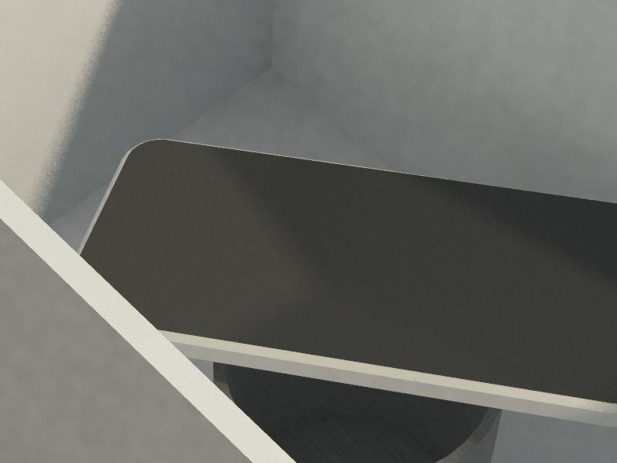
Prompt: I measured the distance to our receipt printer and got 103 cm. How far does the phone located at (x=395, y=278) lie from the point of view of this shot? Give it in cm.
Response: 55.2 cm

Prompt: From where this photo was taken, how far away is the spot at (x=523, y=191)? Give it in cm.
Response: 57.6 cm

